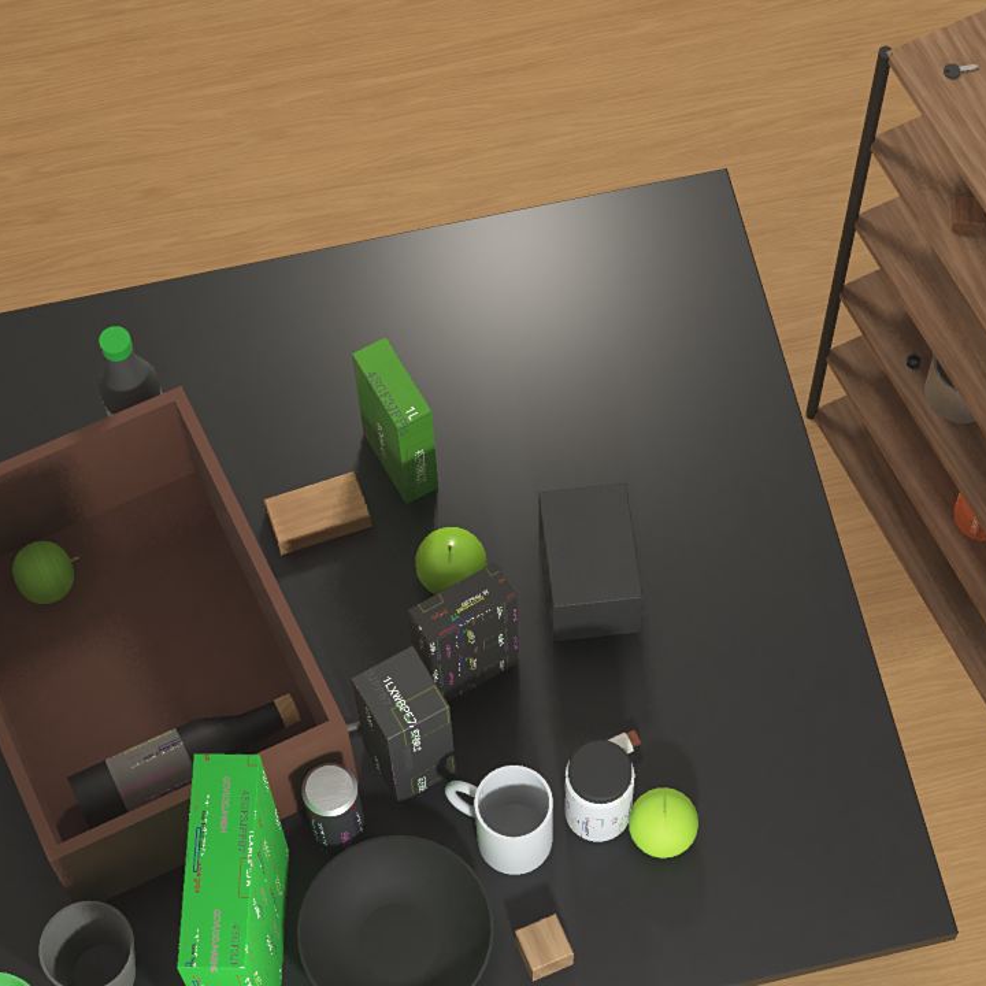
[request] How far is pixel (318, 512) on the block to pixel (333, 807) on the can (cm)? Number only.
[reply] 37
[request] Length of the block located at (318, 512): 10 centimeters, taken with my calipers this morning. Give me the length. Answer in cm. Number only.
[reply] 10
